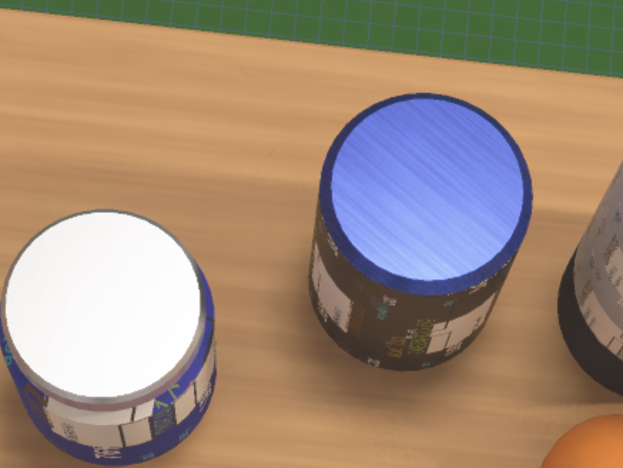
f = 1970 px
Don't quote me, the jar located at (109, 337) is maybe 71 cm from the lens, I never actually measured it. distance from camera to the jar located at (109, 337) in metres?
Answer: It's about 0.669 meters away.
